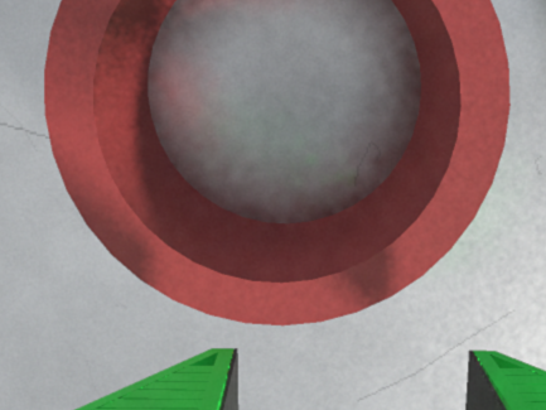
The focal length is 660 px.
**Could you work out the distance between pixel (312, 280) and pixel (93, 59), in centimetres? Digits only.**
6.5

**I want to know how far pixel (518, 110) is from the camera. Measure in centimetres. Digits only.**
18

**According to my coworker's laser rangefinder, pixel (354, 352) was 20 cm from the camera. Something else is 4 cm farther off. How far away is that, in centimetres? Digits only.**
24

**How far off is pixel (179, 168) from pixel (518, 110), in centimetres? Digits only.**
9.7

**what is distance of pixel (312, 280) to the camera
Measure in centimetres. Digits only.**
14.4

